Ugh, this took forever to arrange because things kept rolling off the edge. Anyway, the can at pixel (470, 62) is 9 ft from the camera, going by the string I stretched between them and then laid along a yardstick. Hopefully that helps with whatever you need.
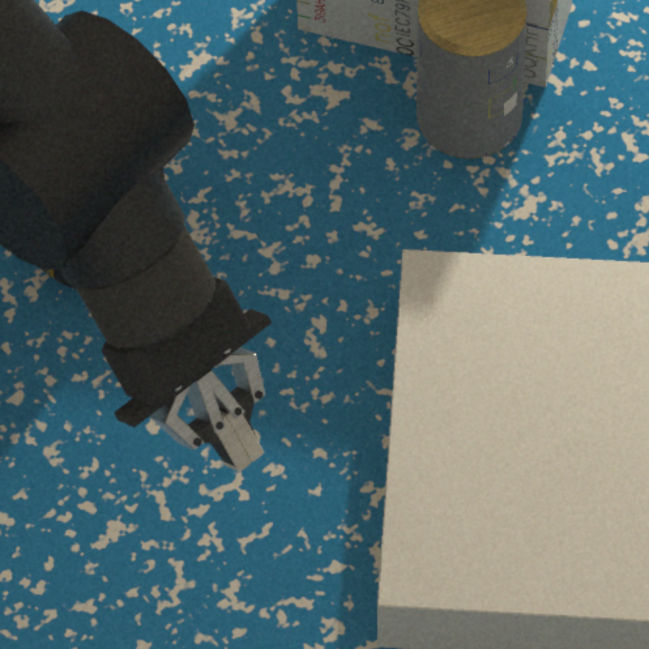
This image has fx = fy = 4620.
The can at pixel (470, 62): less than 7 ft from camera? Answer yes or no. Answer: no
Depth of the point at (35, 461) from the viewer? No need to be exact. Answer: approx. 9 ft
